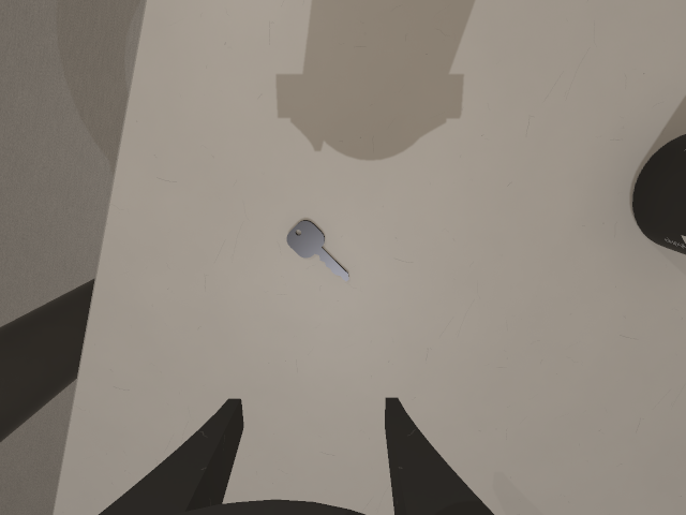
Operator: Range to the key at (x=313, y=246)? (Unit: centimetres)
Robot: 28.4 cm
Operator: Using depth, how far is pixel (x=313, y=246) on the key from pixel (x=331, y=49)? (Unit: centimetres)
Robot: 12.2 cm
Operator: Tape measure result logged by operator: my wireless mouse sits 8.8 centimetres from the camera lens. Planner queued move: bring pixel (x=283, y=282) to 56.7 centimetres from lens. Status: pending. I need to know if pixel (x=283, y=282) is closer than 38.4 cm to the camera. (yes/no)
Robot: Yes
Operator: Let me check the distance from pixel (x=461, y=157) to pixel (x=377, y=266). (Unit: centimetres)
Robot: 8.9 cm
